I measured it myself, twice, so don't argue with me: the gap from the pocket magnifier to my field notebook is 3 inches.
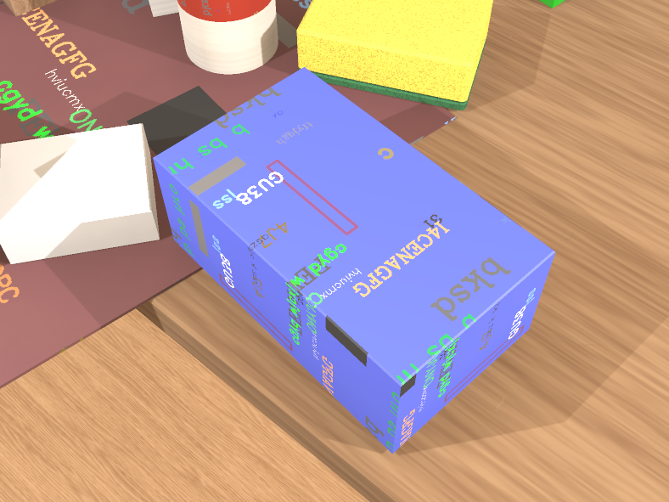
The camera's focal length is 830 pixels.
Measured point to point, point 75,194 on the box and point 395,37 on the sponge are 8 inches apart.
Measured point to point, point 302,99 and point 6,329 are 7 inches apart.
